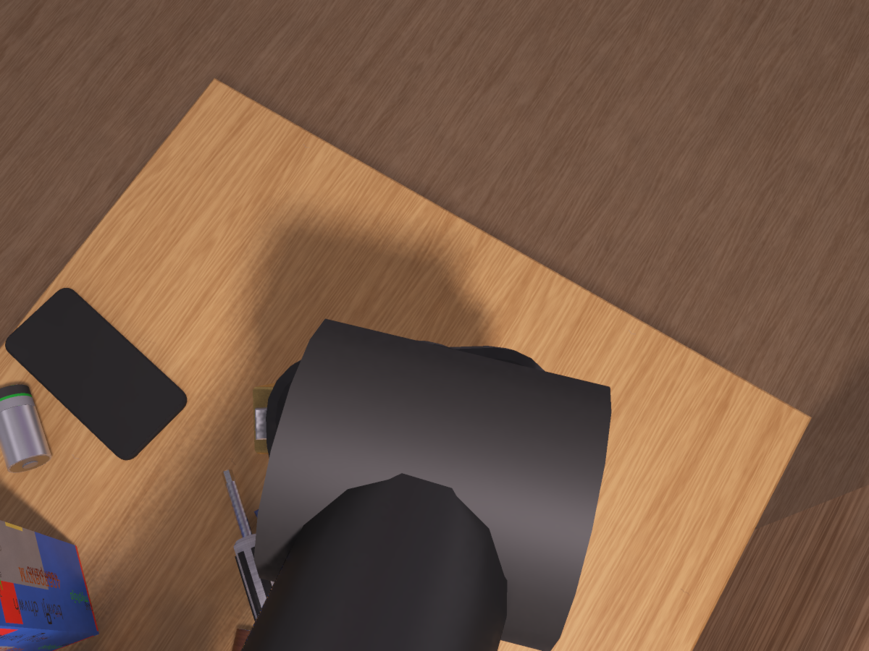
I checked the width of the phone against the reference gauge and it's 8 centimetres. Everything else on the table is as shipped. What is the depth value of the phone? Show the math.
Actual span = 8.0 cm (as stated)
Edge pixels: (64, 405), (127, 340)
Span in pixels = sqrt((127 - 64)^2 + (405 - 340)^2) = 91 px
Focal length: about 1010 px
Distance from the camera = focal length * actual span / span in pixels = 1010 * 8.0 / 91 = 88.8 cm
